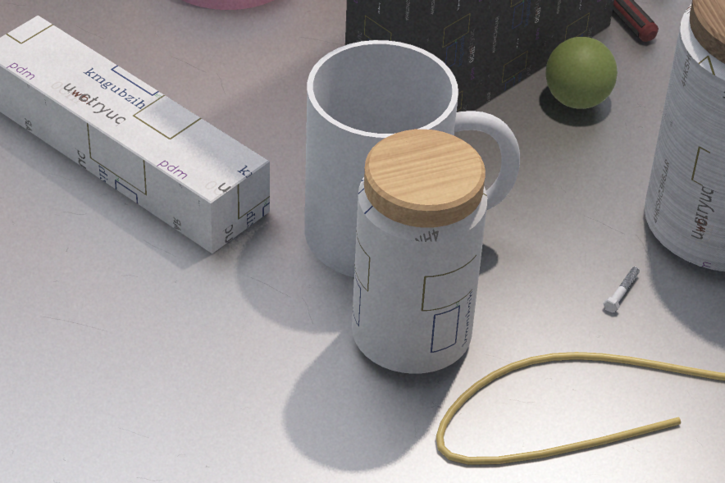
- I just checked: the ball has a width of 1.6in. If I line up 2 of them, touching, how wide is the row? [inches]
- 3.2in
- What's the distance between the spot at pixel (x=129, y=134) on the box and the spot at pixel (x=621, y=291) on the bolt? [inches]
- 10.9in
